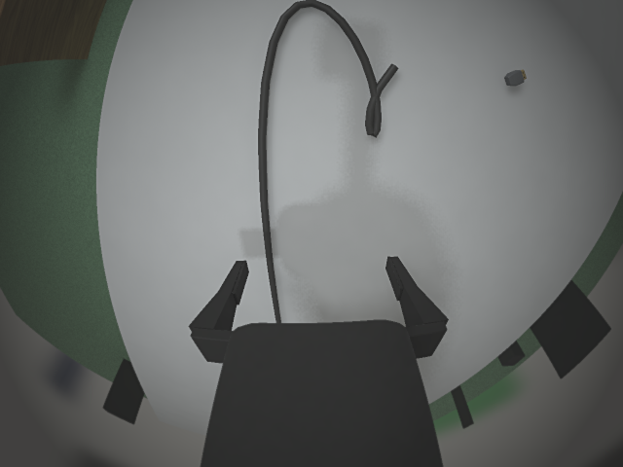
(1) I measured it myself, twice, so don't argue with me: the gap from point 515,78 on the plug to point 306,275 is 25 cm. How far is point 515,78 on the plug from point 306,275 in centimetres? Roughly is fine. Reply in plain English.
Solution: Straight line: 25 cm.
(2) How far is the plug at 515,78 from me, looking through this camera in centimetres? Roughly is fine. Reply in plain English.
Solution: It's 11 cm away.
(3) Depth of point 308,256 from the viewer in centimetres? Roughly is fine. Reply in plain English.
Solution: 20 cm from the camera.
